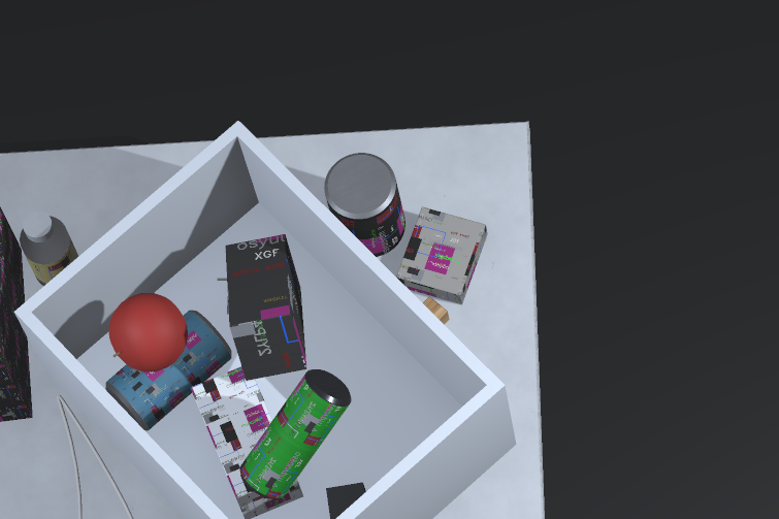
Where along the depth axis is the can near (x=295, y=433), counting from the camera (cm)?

355

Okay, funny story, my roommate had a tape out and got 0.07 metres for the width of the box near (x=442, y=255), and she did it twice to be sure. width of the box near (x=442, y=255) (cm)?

7

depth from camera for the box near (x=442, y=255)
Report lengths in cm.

356

